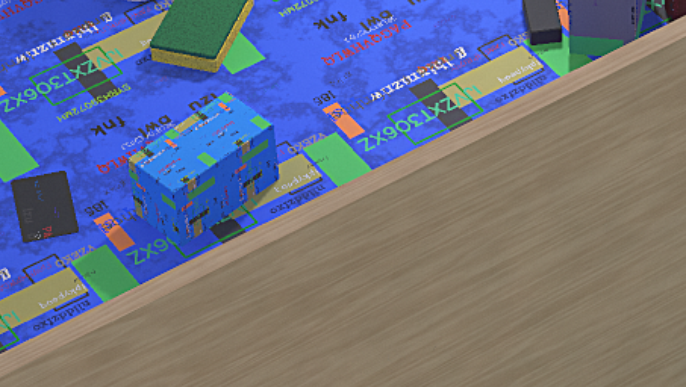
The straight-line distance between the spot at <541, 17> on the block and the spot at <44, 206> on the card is 0.5 metres.
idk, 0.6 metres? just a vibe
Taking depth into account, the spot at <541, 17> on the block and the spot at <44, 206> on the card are 0.5 metres apart.
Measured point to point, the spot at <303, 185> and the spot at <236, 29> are 0.2 metres apart.
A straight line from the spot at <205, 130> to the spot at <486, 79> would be 0.3 metres long.
